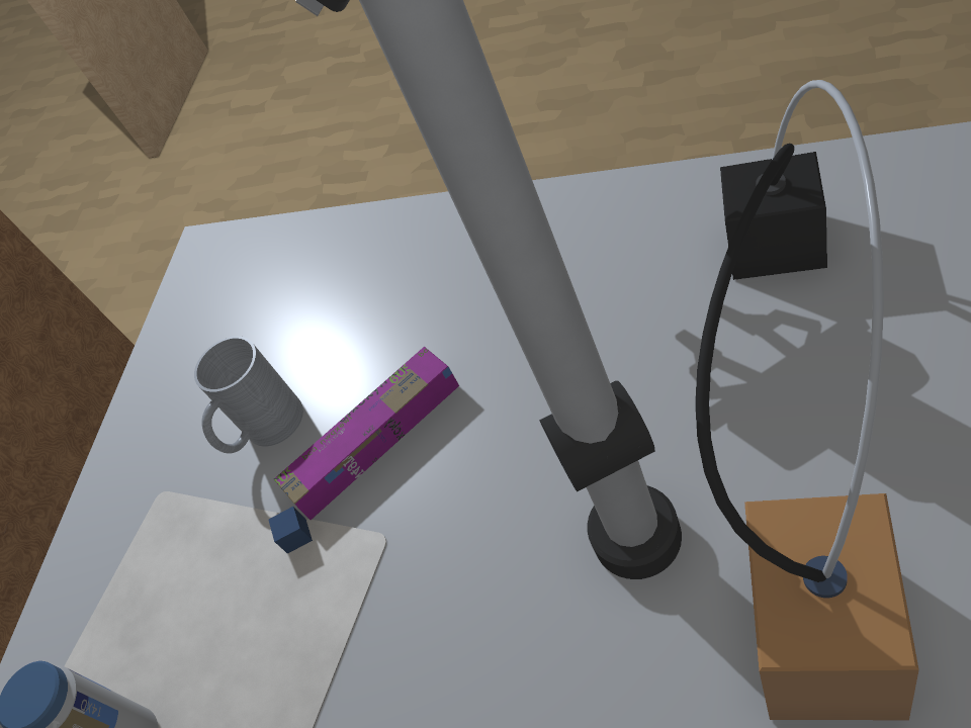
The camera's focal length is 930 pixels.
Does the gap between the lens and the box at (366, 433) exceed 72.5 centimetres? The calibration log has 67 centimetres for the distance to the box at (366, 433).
No.

